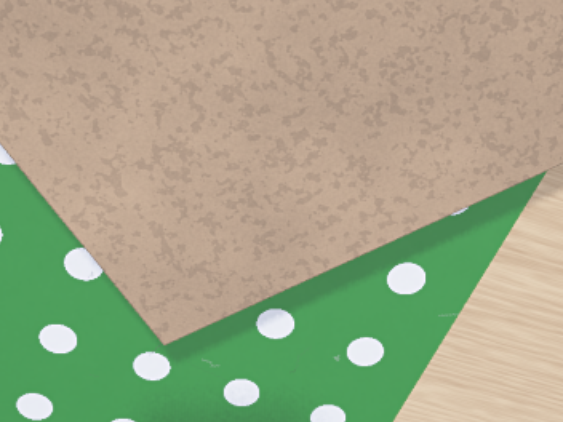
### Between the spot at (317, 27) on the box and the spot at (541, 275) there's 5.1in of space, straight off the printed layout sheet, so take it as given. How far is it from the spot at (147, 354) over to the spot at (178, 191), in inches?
3.9

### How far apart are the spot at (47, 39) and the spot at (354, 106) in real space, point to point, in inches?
2.8

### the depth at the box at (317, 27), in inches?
7.6

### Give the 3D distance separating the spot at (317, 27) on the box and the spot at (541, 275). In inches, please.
5.1

